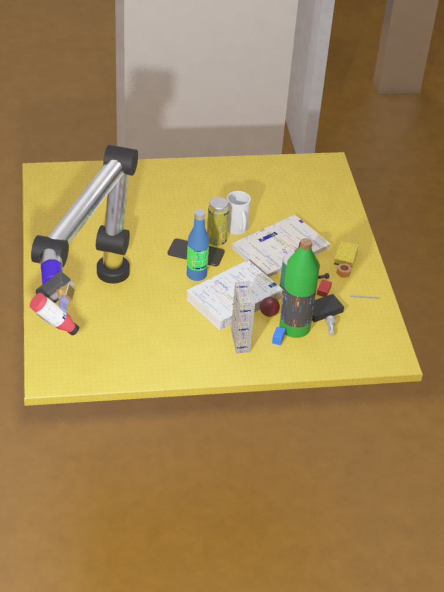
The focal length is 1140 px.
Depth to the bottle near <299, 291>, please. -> 3.03 m
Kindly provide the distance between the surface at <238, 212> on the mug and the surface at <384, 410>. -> 1.11 m
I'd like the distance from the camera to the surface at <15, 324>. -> 4.33 m
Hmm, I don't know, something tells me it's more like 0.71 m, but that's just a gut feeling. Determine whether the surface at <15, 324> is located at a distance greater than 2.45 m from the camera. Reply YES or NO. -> YES
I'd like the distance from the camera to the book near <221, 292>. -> 3.21 m
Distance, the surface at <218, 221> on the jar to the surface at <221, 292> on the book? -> 0.25 m
